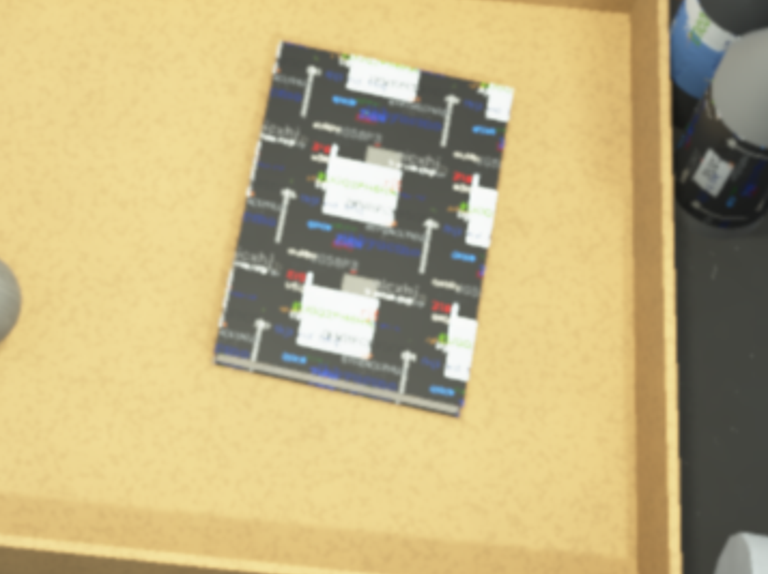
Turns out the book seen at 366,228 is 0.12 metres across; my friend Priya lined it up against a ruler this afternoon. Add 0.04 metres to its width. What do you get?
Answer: 0.16 metres
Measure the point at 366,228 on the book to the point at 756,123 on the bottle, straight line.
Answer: About 0.2 metres
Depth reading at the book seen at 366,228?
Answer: About 1.18 metres
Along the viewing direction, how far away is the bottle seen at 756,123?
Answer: About 1.1 metres
